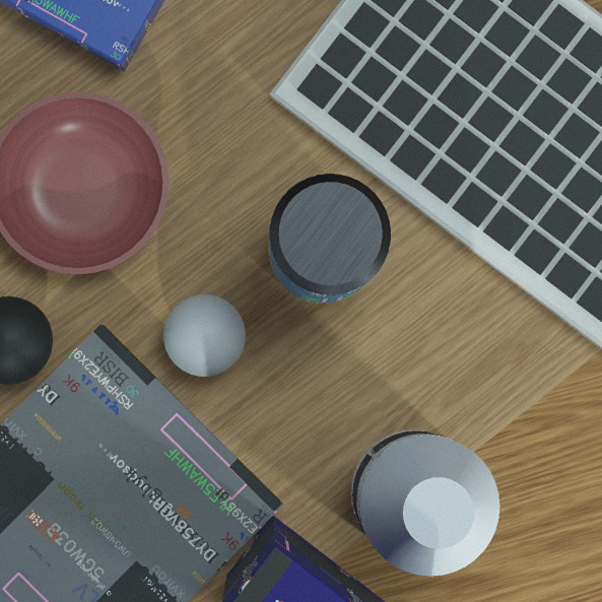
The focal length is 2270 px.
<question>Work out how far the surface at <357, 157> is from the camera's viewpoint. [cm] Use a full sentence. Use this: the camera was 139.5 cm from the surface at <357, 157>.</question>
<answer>The depth of the surface at <357, 157> is 139.5 cm.</answer>
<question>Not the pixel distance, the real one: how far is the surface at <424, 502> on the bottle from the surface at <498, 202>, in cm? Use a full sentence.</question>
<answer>The vector from the surface at <424, 502> on the bottle to the surface at <498, 202> has a length of 25.8 cm.</answer>
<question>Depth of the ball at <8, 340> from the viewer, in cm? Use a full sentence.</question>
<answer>The distance from the camera to the ball at <8, 340> is 135.1 cm.</answer>
